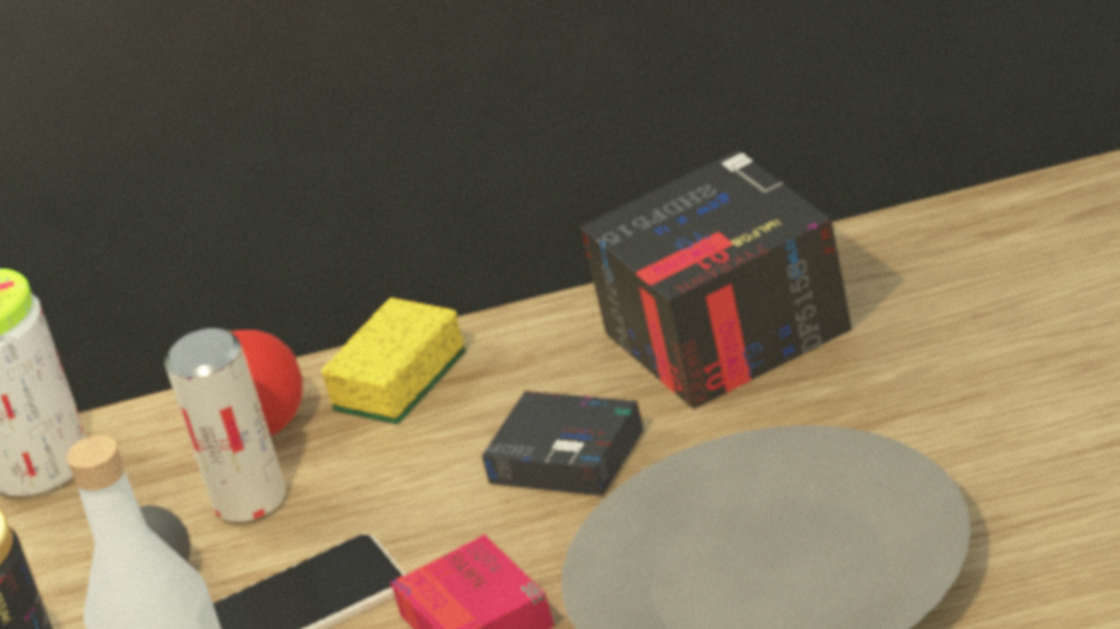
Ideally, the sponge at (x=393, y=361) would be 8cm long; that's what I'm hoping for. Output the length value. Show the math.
Depth ≈ 257.9 cm
Endpoints: (345, 412), (444, 309)
Apparent size = √((444 − 345)² + (412 − 309)²) = 143 px
Focal length ≈ 3620 px
True size = depth × apparent size / focal length = 257.9 × 143 / 3620 = 10.2 cm
